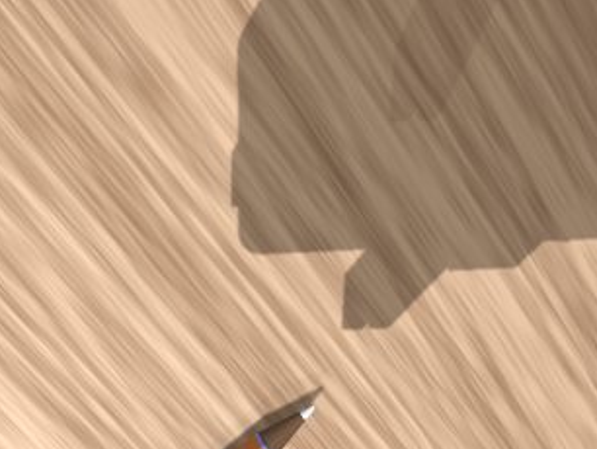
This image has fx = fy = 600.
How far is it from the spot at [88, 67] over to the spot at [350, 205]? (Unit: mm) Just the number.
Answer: 78
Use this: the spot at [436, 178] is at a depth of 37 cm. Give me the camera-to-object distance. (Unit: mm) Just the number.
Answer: 370
